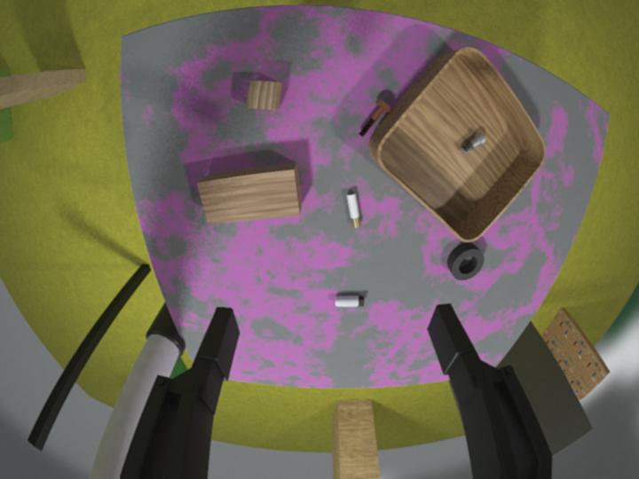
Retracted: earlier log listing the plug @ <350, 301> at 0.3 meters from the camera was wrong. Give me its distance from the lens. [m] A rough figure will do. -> Somewhere near 0.38 meters.
